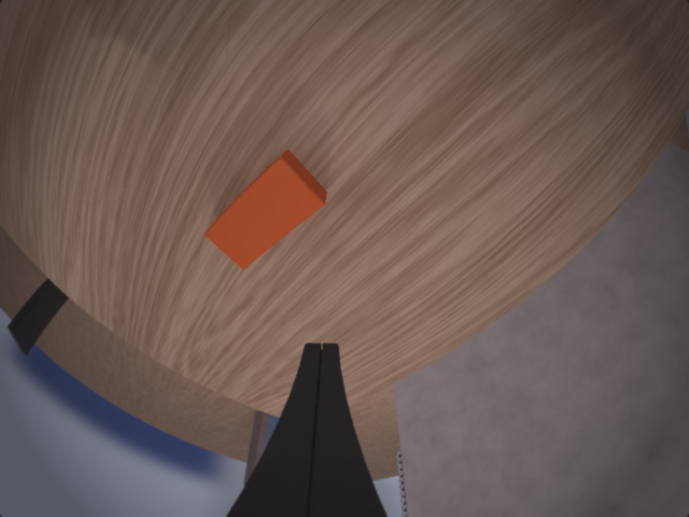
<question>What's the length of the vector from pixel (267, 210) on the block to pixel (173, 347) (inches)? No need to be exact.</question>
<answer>10 inches</answer>
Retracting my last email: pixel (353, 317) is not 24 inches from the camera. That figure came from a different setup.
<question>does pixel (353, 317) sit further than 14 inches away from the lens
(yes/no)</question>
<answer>no</answer>
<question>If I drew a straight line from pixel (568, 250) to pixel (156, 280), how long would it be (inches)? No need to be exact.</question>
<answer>15 inches</answer>
